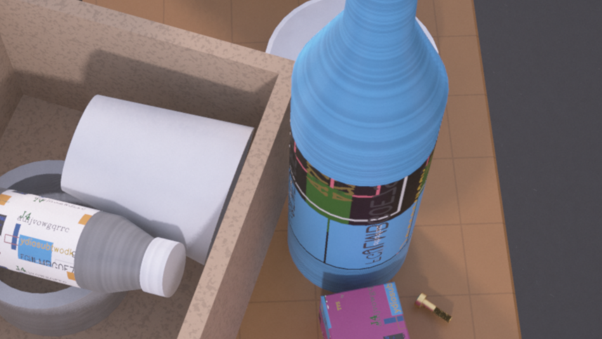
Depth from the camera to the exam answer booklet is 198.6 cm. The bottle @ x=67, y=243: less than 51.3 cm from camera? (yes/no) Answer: no
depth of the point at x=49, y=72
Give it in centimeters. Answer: 72.2
